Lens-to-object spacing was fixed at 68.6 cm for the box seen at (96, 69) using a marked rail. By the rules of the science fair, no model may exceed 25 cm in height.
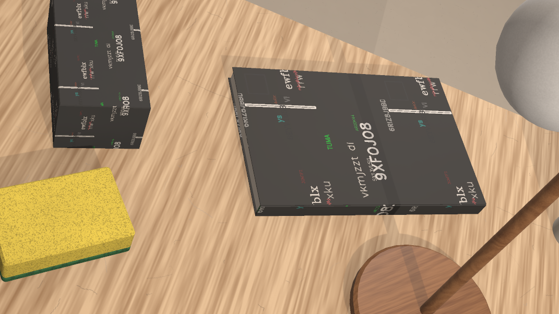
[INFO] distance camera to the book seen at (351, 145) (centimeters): 78.4
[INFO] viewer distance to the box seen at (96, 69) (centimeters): 68.6
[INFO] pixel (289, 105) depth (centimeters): 78.9
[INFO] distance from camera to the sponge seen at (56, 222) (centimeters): 62.8
